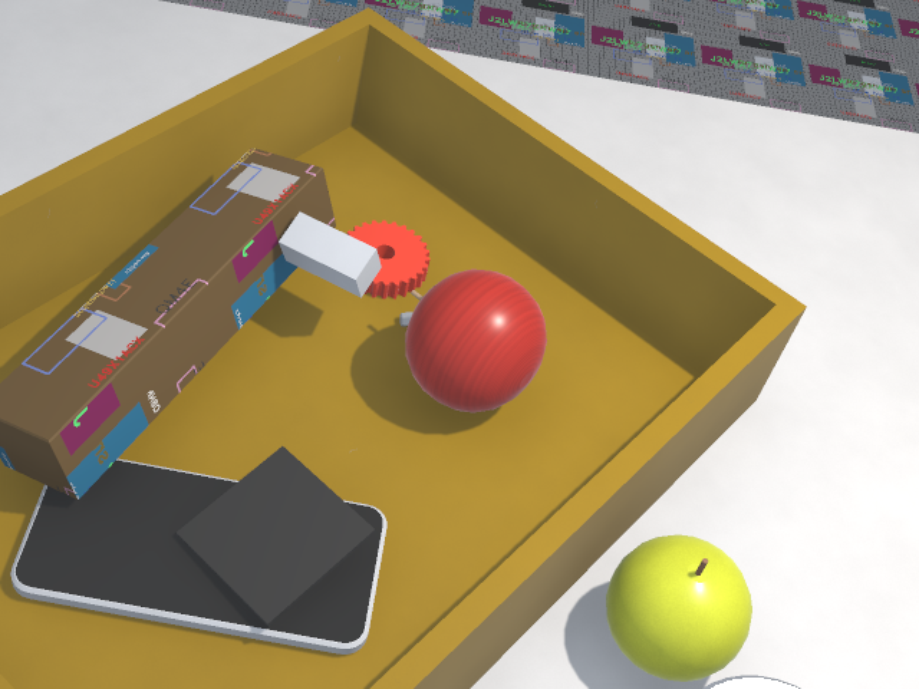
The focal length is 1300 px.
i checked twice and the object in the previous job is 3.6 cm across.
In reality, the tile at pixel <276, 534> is 6.1 cm wide.
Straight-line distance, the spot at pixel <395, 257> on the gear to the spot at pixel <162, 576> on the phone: 22.4 cm.
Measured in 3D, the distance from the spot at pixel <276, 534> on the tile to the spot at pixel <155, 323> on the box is 11 cm.
